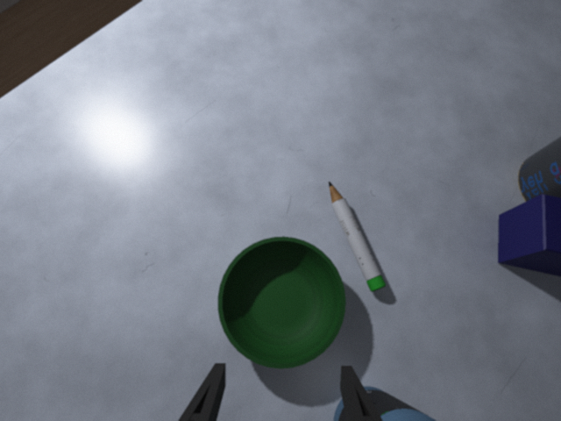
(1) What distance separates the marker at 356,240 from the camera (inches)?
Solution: 10.4 inches
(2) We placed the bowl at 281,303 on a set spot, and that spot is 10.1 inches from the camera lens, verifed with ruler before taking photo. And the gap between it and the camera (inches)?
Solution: 10.1 inches
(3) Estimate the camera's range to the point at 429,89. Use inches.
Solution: 12.8 inches
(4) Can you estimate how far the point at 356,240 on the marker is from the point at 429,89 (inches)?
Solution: 6.7 inches
